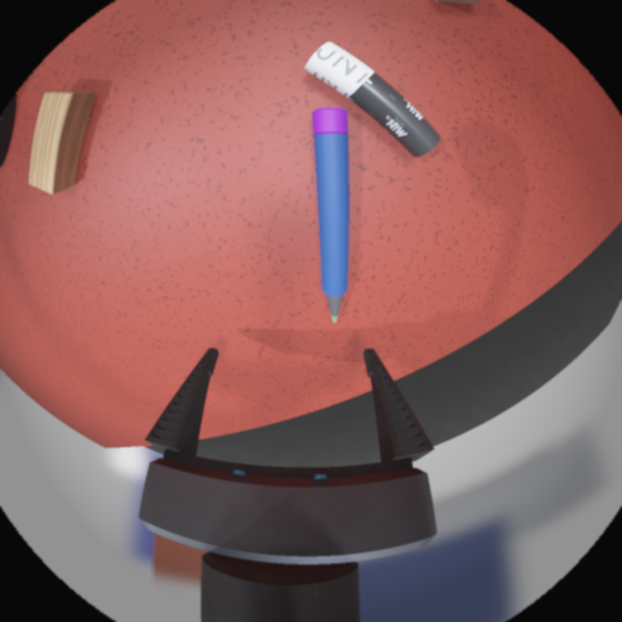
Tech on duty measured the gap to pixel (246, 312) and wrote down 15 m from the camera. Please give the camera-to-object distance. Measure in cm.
Roughly 15 cm. The 15 m figure must have the wrong number or unit.
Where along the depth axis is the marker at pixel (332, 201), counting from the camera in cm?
9.2 cm
